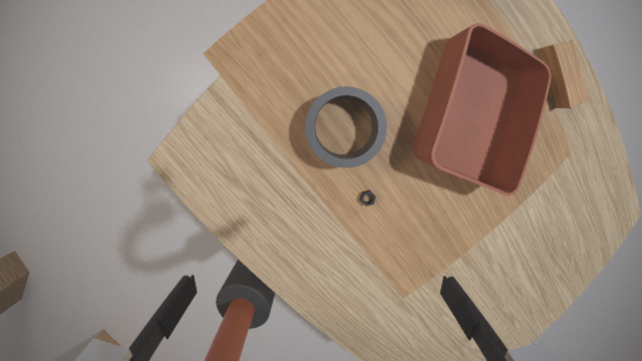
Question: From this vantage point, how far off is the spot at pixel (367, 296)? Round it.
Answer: Around 45 centimetres.

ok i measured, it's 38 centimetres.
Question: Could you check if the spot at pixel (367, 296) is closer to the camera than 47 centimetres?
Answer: Yes.

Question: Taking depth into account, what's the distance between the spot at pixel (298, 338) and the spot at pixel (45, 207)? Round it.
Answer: Around 135 centimetres.

